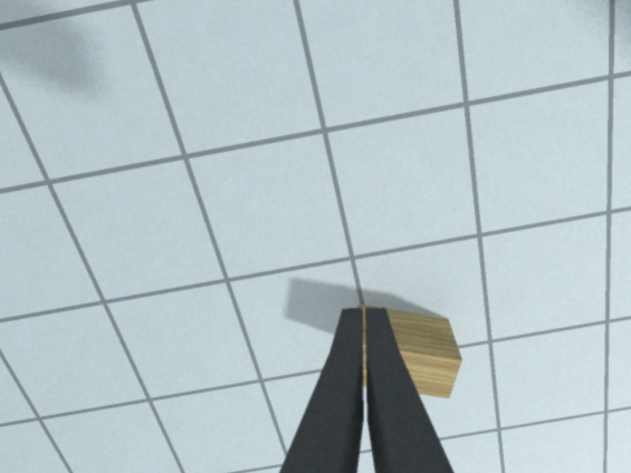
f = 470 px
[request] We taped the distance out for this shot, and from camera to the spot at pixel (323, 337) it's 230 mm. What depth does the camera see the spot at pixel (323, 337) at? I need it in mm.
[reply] 230
